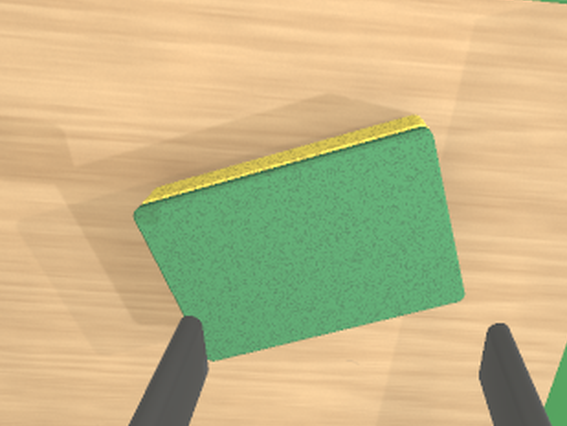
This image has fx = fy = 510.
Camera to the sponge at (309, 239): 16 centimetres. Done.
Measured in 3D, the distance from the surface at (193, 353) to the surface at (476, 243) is 12 centimetres.
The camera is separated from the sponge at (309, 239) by 16 centimetres.
